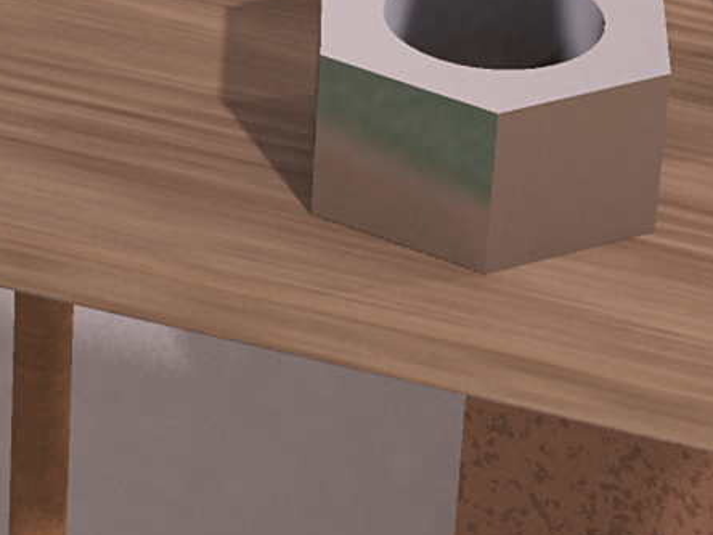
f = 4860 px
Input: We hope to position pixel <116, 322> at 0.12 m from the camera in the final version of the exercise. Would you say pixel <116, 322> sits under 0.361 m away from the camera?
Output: no
